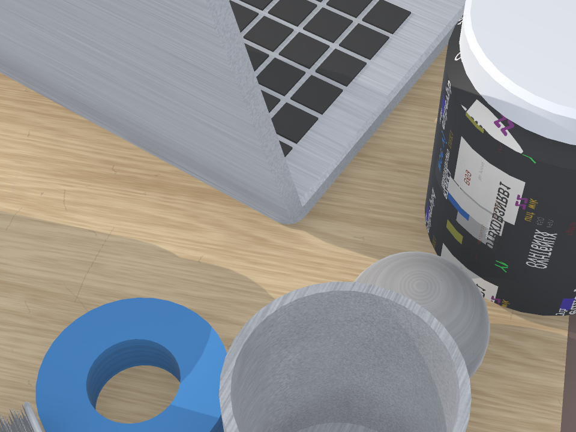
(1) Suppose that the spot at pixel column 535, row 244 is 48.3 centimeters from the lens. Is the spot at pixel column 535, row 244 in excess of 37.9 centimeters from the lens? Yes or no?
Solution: yes
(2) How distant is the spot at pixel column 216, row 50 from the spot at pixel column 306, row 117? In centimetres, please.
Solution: approx. 18.8 centimeters
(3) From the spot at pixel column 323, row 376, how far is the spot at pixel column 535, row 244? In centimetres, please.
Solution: approx. 11.7 centimeters
